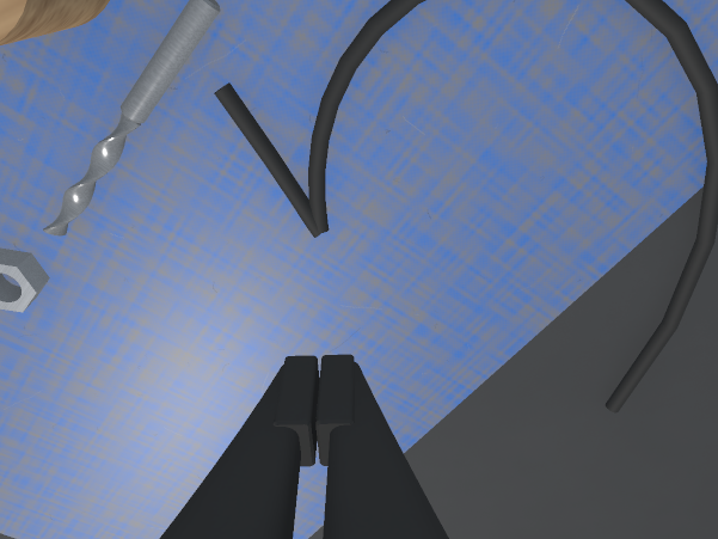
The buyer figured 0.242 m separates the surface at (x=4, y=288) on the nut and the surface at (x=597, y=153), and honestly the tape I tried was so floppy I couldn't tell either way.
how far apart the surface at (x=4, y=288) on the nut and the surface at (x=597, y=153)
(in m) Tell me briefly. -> roughly 0.212 m
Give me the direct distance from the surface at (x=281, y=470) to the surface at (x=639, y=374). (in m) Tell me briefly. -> Straight line: 0.184 m.
